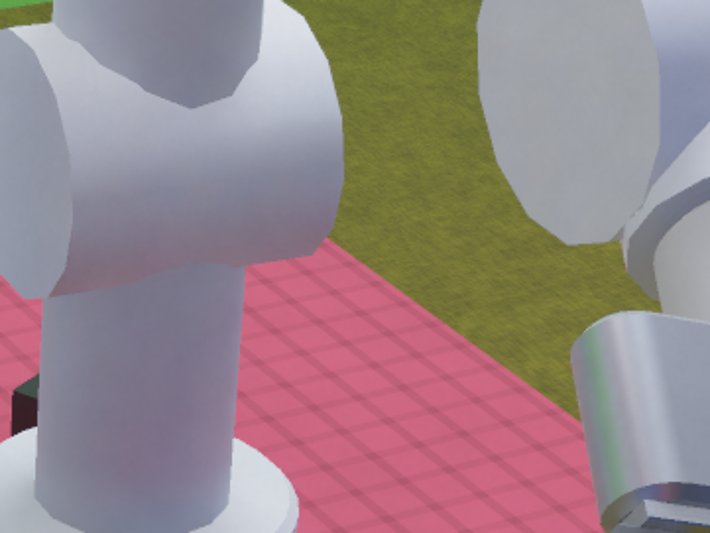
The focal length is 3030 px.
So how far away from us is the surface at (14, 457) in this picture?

approx. 124.8cm

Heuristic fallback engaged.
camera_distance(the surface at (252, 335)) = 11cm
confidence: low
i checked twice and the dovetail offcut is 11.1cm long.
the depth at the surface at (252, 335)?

approx. 144.4cm

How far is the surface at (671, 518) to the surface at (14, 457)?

approx. 47.7cm

